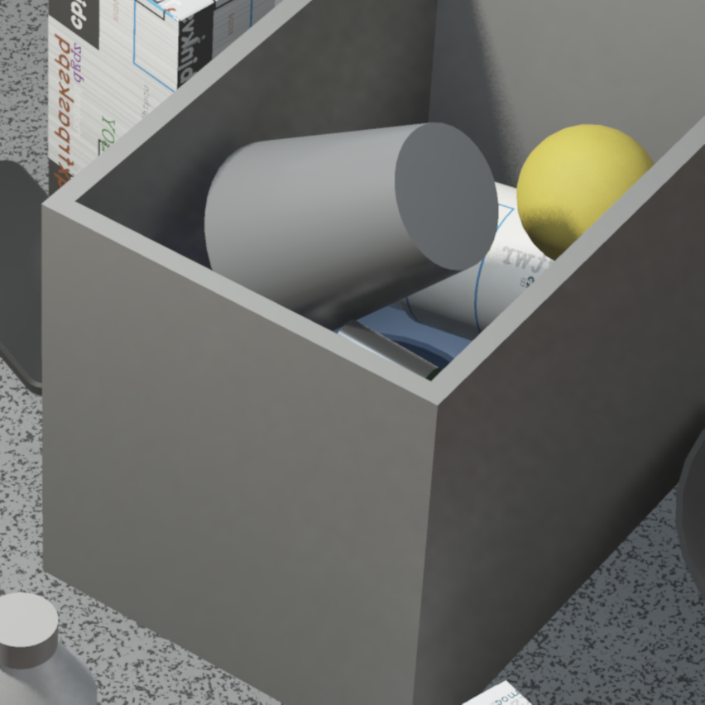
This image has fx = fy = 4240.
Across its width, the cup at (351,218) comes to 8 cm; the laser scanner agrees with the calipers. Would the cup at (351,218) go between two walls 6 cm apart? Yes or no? No.
